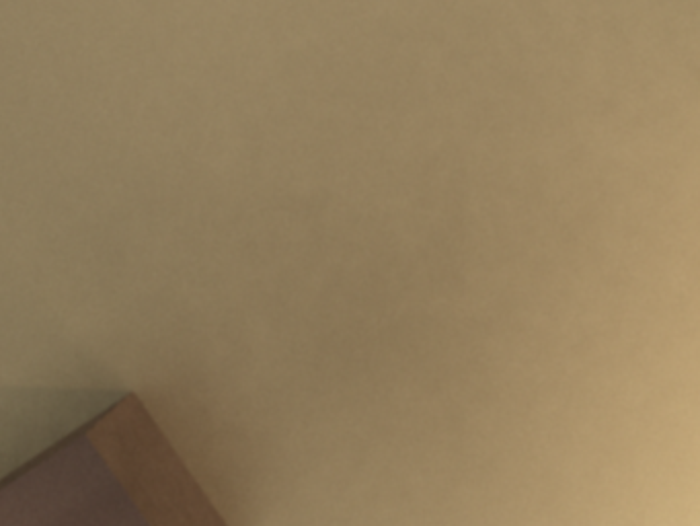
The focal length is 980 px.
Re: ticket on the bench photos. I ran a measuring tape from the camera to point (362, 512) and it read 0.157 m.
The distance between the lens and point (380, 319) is 0.155 m.
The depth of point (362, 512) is 0.157 m.
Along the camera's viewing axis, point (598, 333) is 0.155 m out.
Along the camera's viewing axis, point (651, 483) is 0.157 m out.
